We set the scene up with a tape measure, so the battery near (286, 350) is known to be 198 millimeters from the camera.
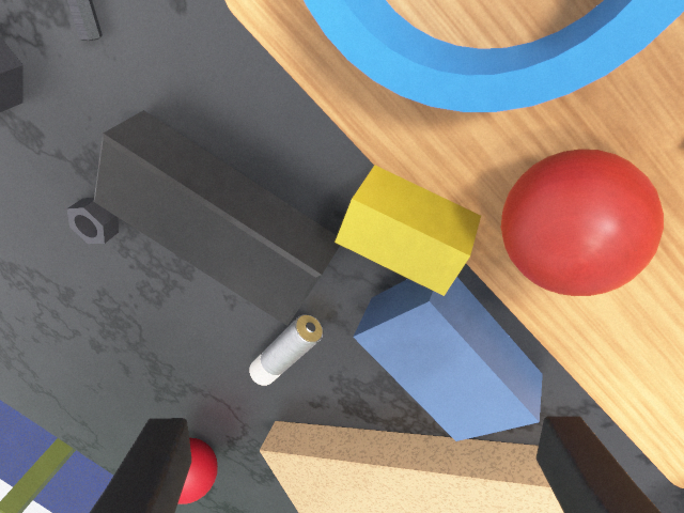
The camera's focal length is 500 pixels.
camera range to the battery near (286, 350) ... 198 millimeters
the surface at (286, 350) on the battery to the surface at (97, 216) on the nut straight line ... 91 millimeters
